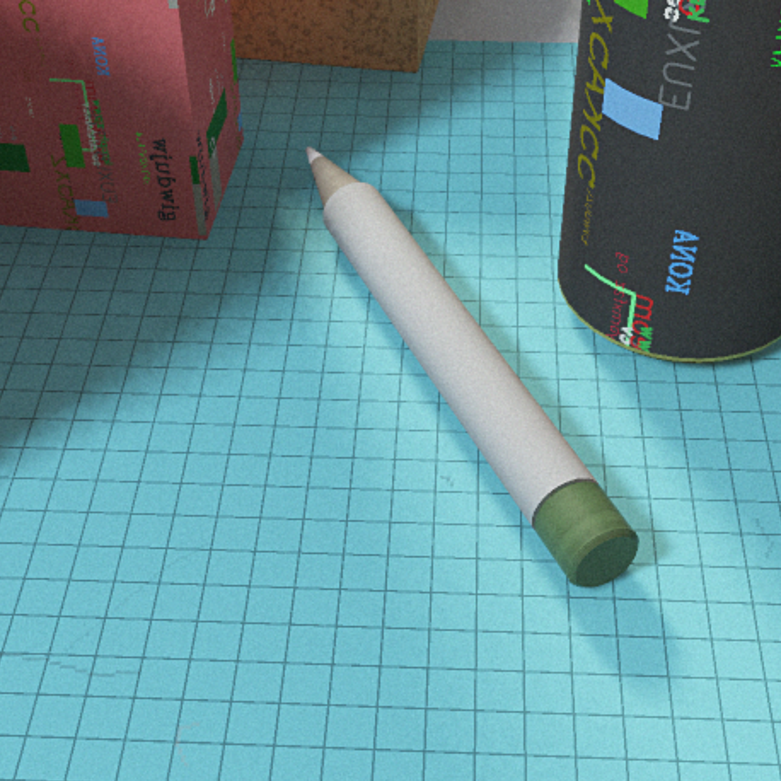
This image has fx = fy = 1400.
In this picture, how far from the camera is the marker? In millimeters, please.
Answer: 266 millimetres.
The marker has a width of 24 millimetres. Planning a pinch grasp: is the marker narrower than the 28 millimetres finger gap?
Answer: Yes.
